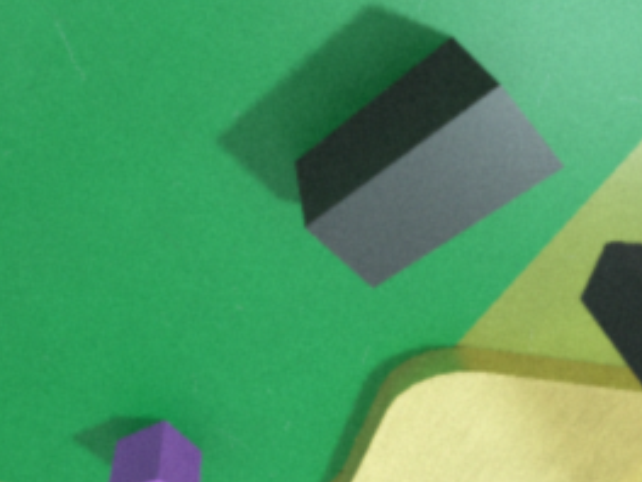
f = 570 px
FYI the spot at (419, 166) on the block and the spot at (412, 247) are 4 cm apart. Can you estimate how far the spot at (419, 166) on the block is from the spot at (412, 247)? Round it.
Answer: I get 4 cm.
